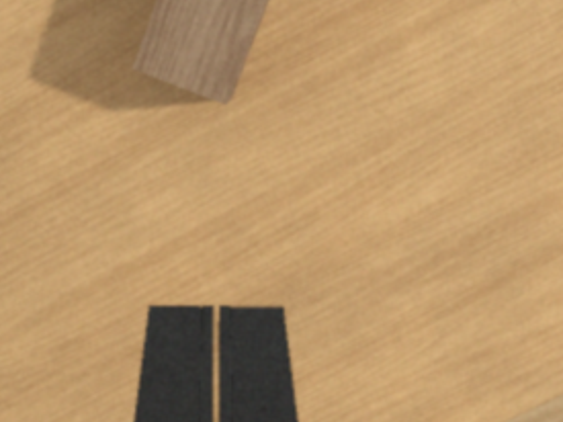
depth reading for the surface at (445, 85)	485 mm
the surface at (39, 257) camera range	495 mm
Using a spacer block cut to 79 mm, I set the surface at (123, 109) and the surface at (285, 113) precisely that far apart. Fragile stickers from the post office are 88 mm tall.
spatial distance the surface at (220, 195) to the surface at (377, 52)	102 mm
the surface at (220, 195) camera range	503 mm
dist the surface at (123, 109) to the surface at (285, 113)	79 mm
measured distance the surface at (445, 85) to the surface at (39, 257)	217 mm
